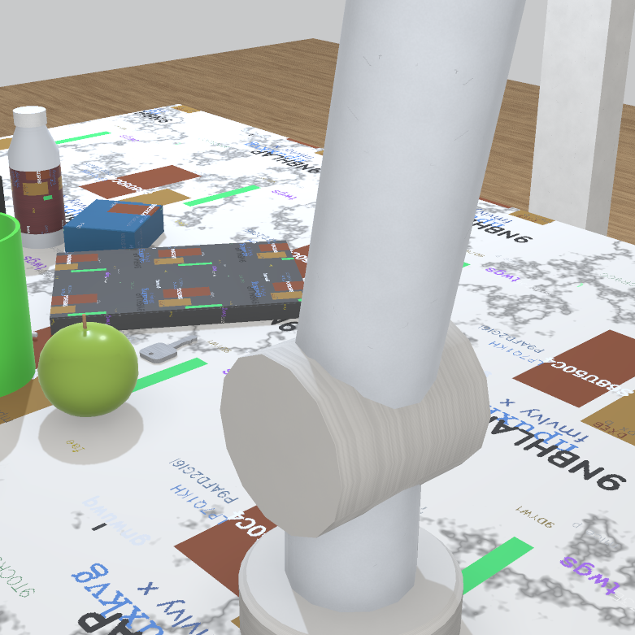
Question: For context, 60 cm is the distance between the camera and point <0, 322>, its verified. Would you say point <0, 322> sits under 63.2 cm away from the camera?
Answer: Yes.

